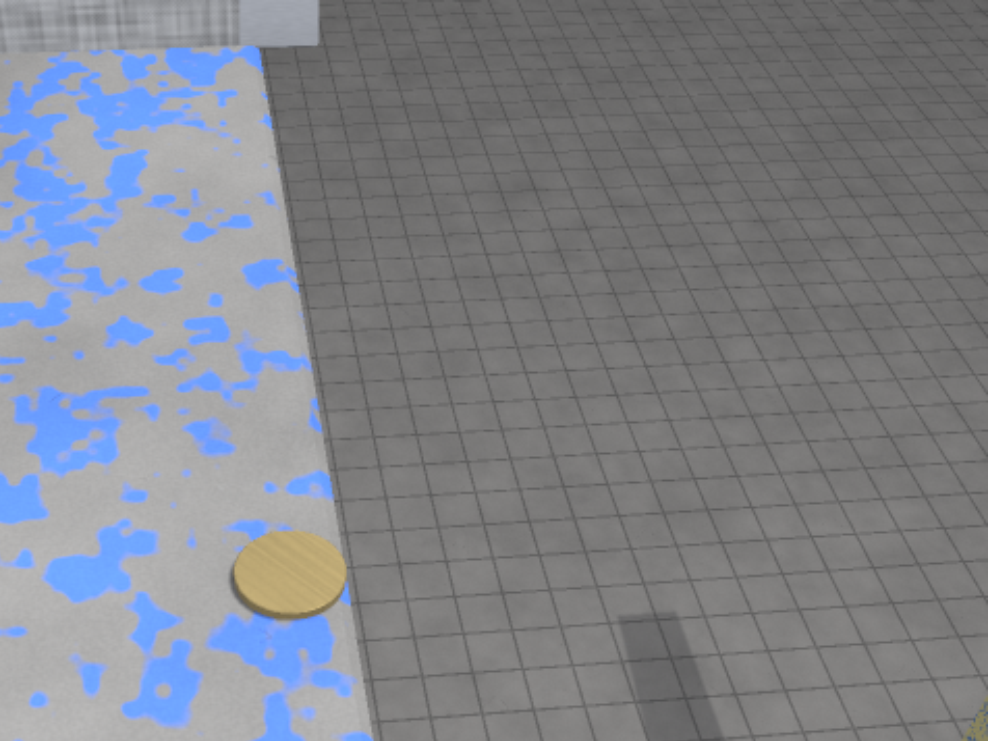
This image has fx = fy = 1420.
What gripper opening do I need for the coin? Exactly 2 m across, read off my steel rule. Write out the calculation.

2 m can't be right, so I'll go by the picture.
Depth ~ 23.8 cm
Edge pixels: (235, 574), (345, 574)
Span in the image = 345 - 235 = 110 px
Physical span = depth * span in the image / focal length = 23.8 * 110 / 1420 = 1.8 cm
